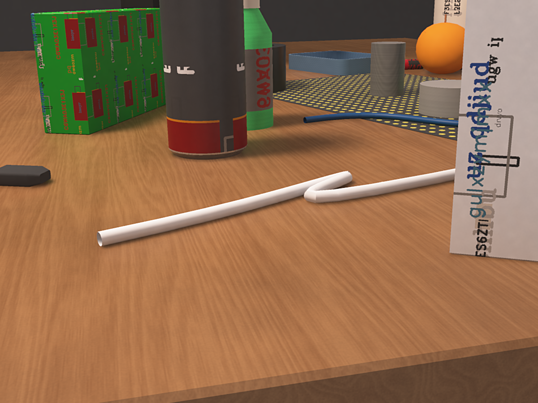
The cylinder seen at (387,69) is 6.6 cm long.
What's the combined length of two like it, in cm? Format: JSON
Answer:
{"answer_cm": 13.2}
